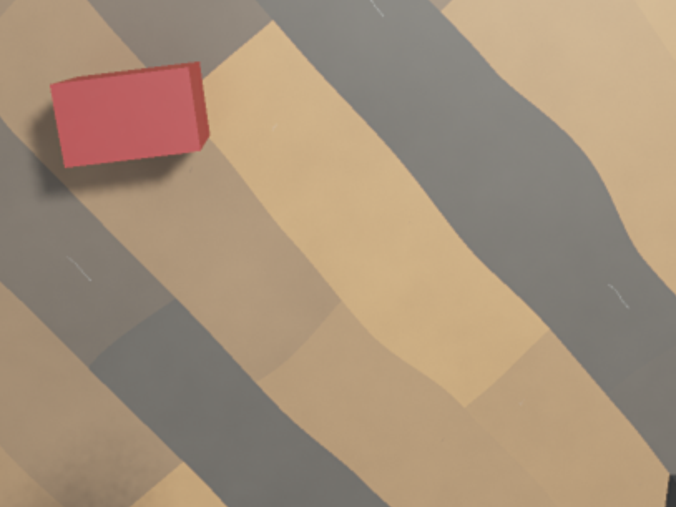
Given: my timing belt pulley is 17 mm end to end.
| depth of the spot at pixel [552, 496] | 395 mm |
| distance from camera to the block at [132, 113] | 302 mm |
